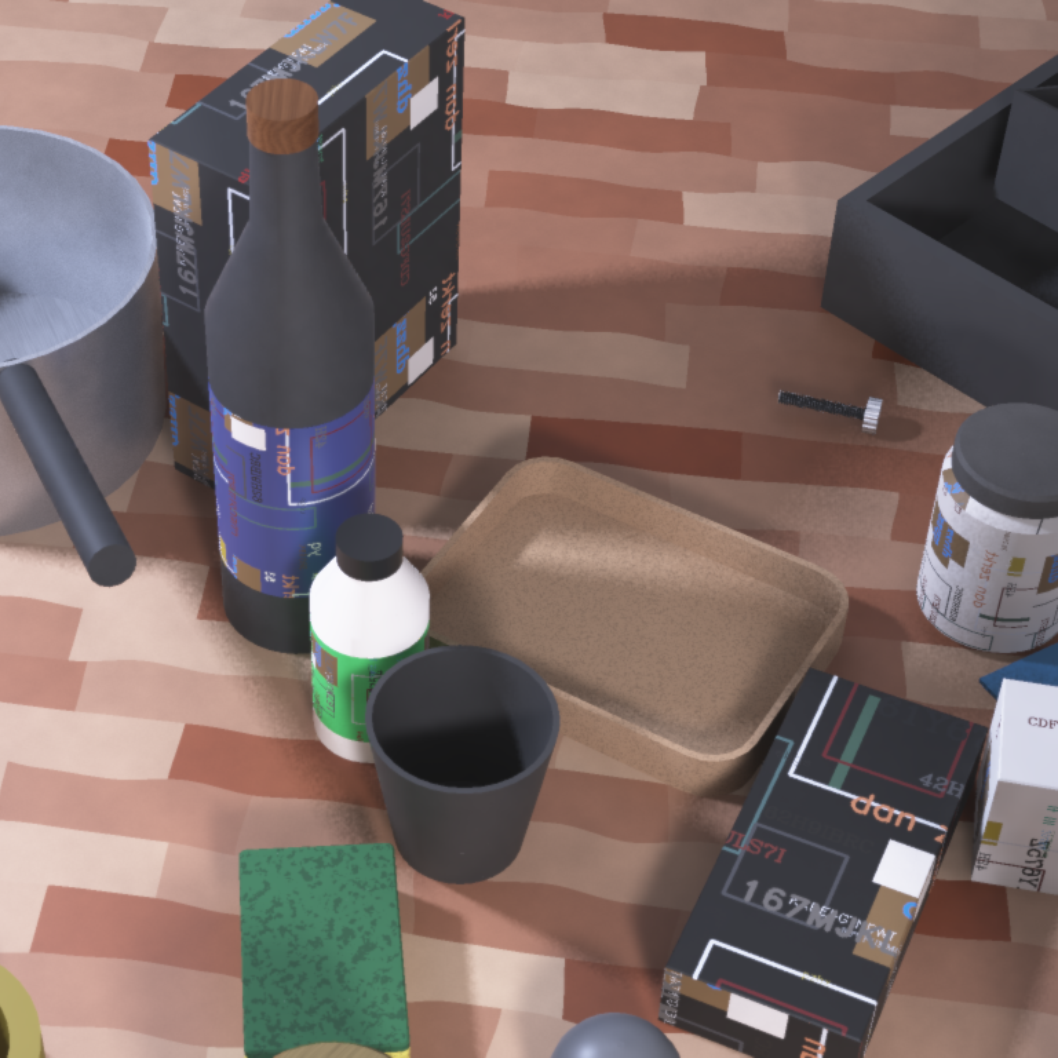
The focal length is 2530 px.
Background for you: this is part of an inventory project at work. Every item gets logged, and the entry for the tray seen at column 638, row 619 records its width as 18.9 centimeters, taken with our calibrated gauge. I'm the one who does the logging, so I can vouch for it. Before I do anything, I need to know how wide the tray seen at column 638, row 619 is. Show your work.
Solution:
True span ≈ 18.9 cm (your figure)
There's nothing to calculate: the width is 18.9 cm.
